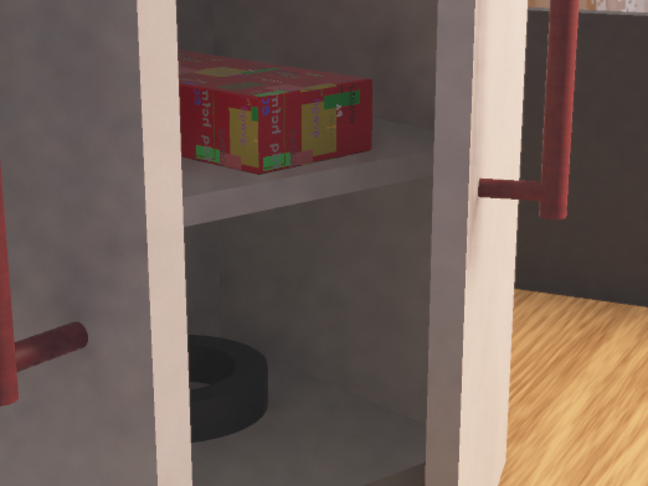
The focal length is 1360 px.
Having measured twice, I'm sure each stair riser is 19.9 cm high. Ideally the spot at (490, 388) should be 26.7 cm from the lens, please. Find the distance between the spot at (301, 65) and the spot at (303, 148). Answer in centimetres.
around 16.8 centimeters
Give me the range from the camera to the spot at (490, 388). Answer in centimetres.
around 64.8 centimeters
